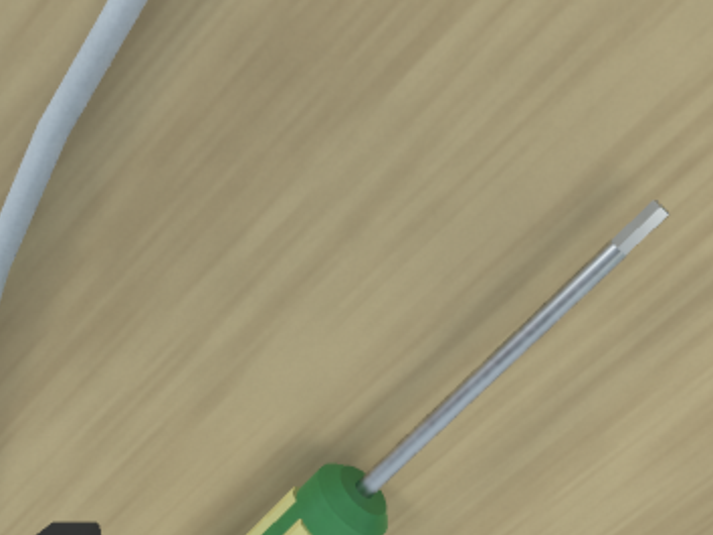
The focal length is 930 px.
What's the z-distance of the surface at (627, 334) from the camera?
Depth: 17.8 centimetres.
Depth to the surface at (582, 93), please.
I'd say 16 centimetres.
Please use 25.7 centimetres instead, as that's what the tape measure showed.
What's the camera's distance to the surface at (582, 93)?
That's 25.7 centimetres.
